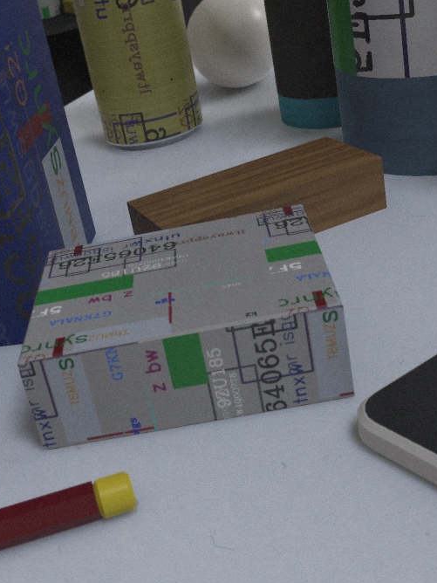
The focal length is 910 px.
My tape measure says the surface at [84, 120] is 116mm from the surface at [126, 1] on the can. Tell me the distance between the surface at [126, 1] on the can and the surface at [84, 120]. 116mm
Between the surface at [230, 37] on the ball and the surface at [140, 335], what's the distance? 296mm
